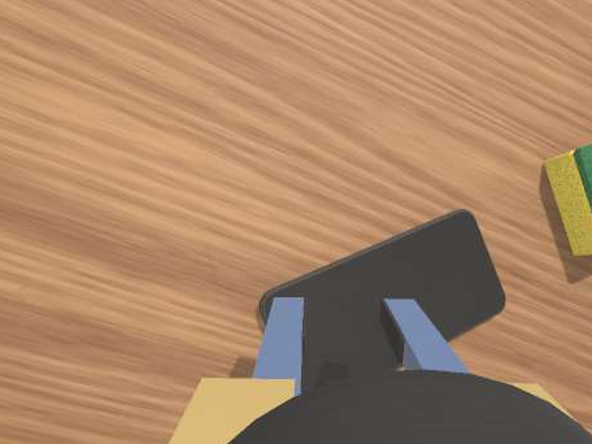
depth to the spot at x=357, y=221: 8.5 inches.
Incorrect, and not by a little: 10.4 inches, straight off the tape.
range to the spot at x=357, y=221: 10.4 inches.
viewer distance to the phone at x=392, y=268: 10 inches.
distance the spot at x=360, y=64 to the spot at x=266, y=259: 6.6 inches.
